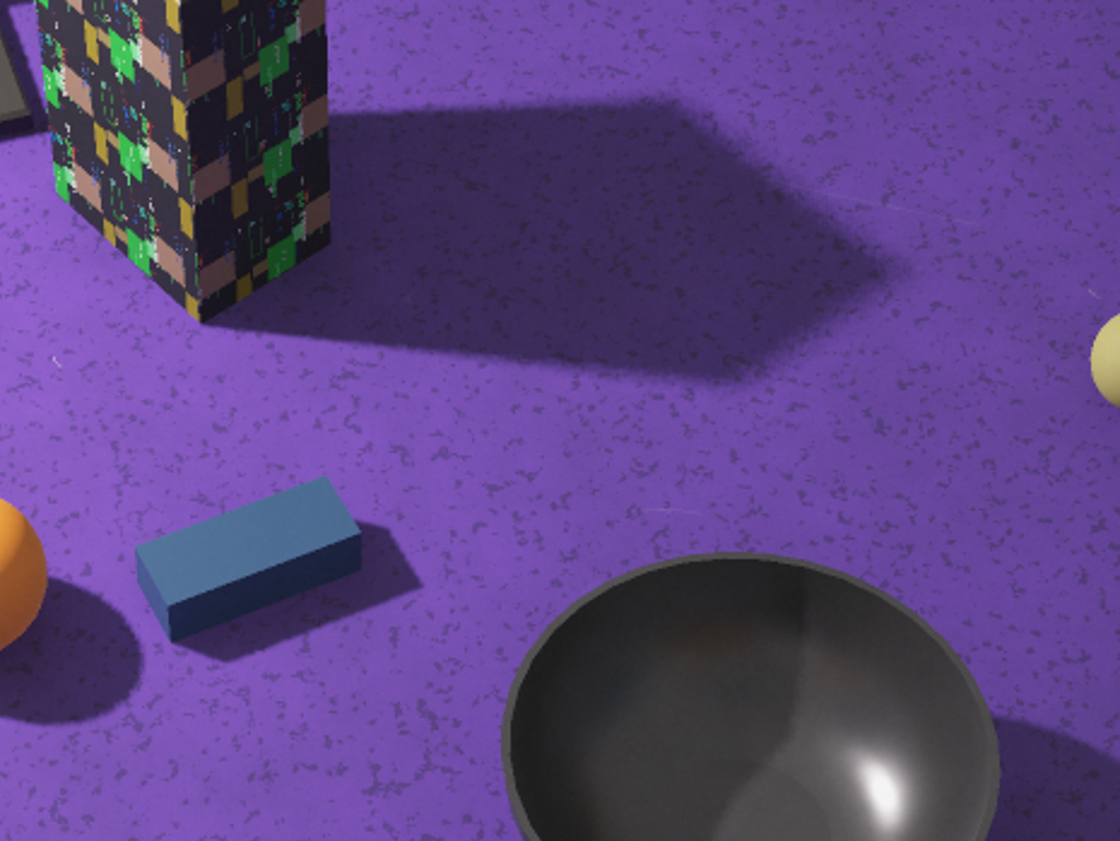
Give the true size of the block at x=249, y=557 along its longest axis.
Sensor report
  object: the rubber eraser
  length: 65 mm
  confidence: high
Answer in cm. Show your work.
Depth ≈ 117.8 cm
Endpoints: (146, 597), (353, 518)
Span in pixels = sqrt((353 - 146)^2 + (597 - 518)^2) = 222 px
Focal length ≈ 3320 px
Real span = depth * span in pixels / focal length = 117.8 * 222 / 3320 = 7.9 cm
